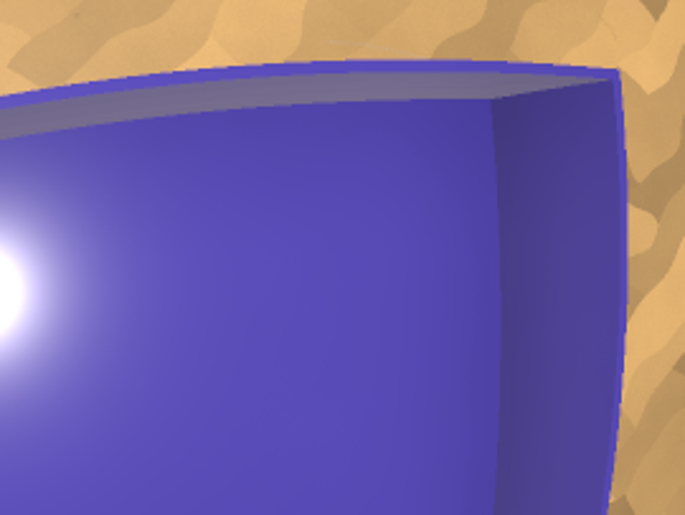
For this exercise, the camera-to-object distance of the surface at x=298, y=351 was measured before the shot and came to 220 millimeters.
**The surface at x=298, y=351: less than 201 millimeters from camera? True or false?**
false

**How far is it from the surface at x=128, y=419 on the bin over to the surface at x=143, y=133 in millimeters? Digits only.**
92

